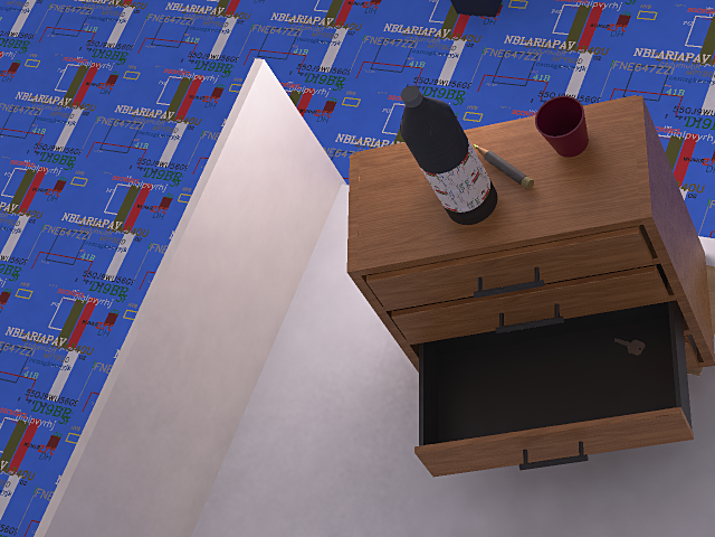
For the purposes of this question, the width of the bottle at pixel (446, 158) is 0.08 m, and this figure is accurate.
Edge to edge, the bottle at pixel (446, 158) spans 0.08 m.
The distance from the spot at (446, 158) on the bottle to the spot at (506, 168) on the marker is 0.19 m.
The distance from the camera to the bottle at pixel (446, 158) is 2.73 m.
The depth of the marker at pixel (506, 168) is 2.89 m.
